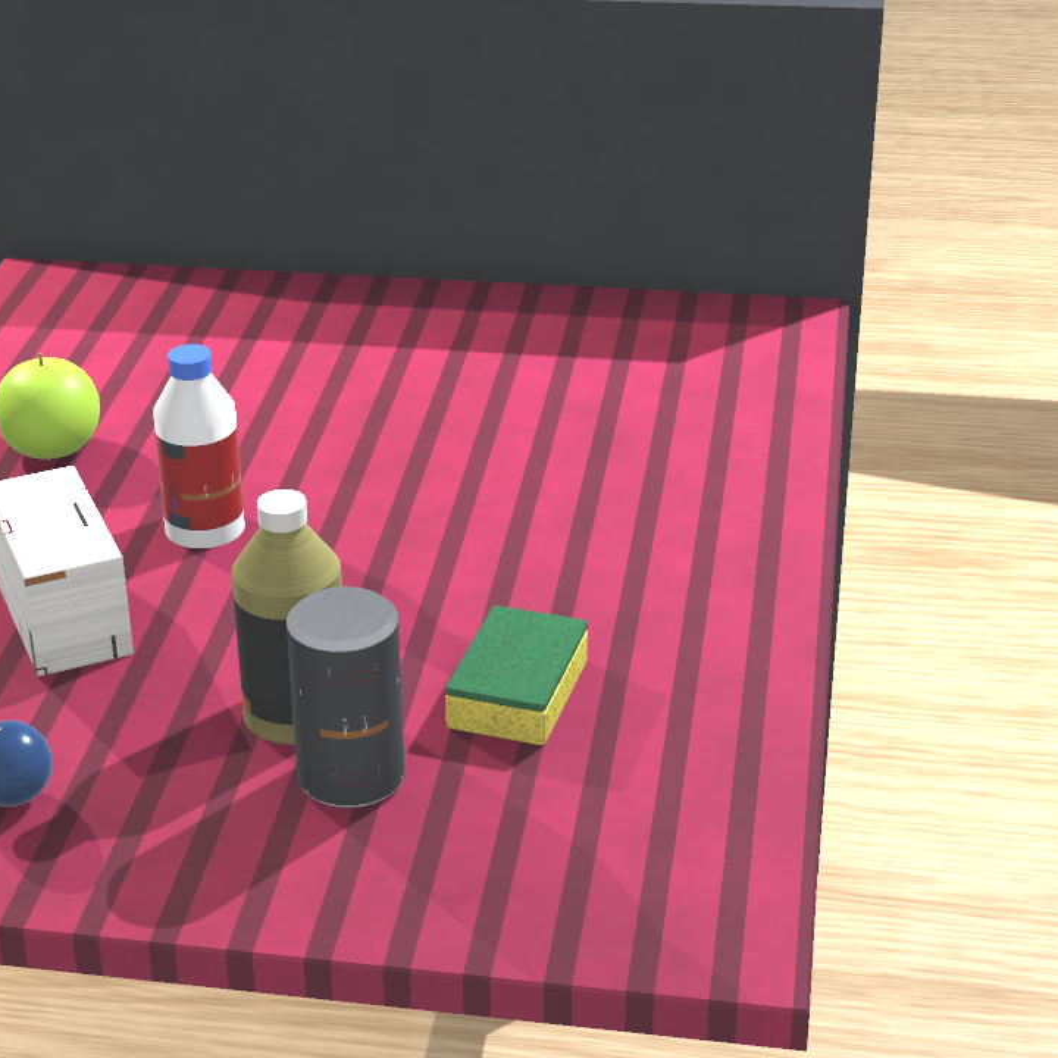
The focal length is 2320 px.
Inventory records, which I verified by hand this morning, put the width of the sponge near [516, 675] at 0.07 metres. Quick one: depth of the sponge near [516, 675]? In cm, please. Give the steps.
True span = 7.0 cm (your figure)
Opposite edges: (459, 663), (573, 684)
Span in pixels = sqrt((573 - 459)^2 + (684 - 663)^2) = 116 px
Distance = focal length * true span / span in pixels = 2320 * 7.0 / 116 = 140.0 cm
